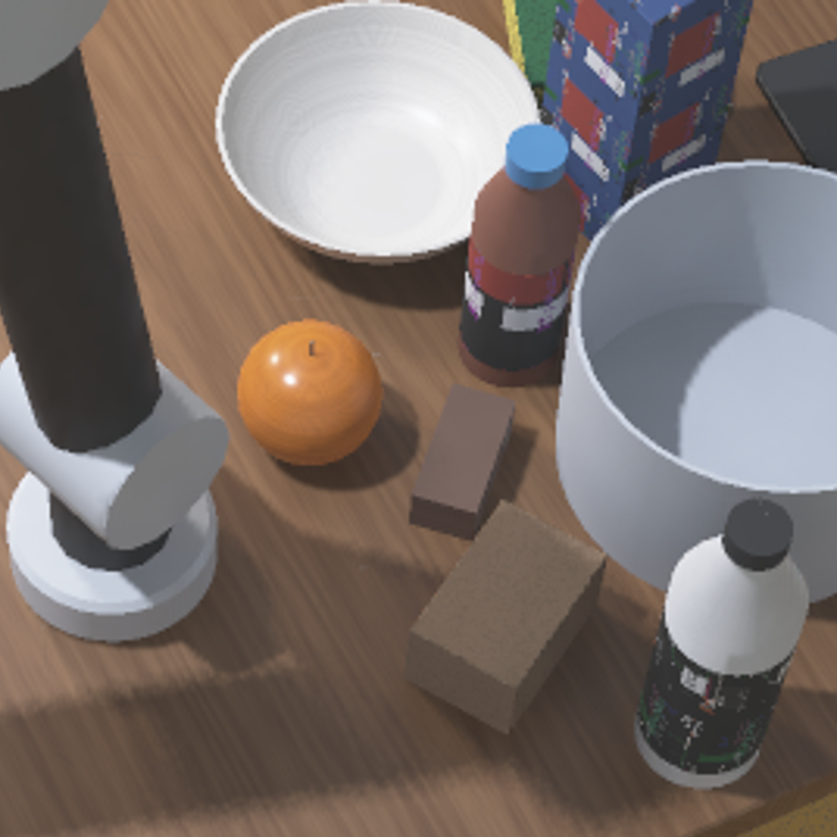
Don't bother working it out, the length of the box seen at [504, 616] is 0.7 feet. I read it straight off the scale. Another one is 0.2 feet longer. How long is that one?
0.9 feet.

